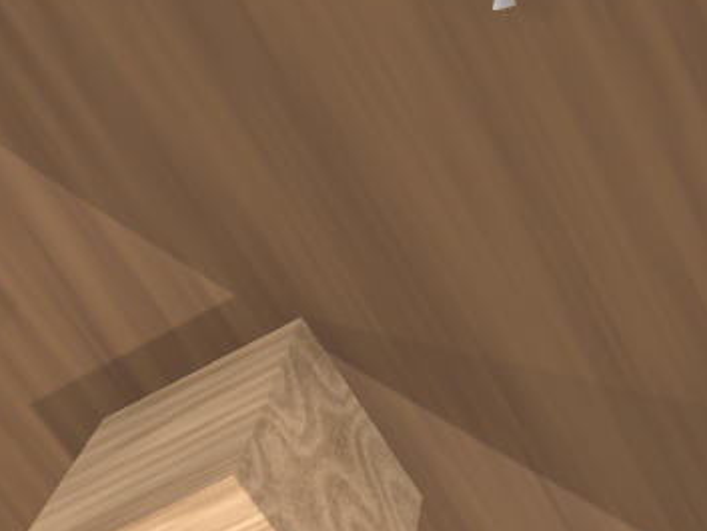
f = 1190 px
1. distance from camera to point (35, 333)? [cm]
Its depth is about 26.1 centimetres.
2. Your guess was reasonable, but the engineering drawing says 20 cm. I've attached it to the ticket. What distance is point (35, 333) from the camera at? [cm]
20 centimetres, as you mentioned.
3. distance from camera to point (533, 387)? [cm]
Depth: 19.1 centimetres.
